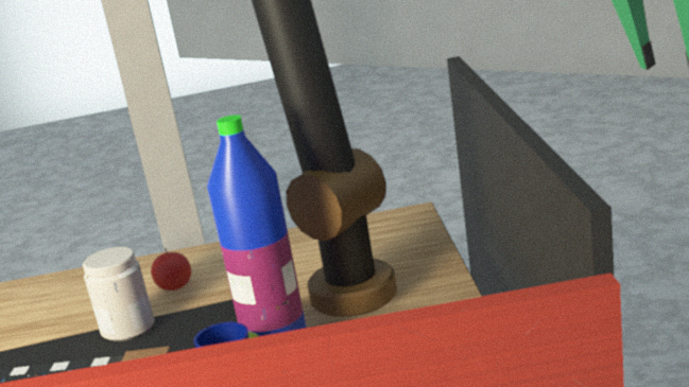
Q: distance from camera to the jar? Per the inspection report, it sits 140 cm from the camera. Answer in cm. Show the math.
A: Distance = 140.0 cm (from the question)
So the depth is 140.0 cm.
